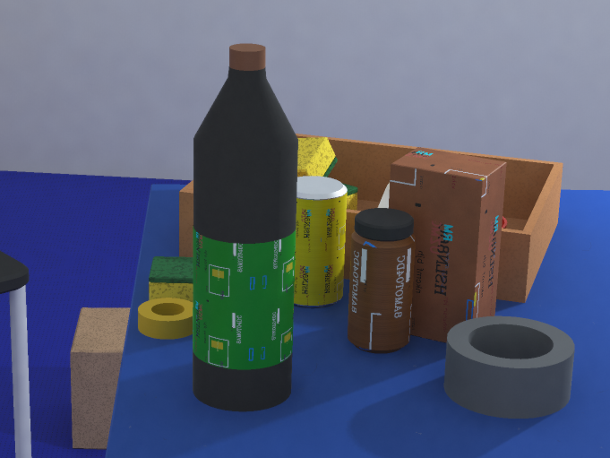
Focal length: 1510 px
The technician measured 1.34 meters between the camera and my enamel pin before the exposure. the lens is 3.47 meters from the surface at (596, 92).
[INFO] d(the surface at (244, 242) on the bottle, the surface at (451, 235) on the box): 0.2 meters
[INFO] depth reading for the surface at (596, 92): 3.47 meters
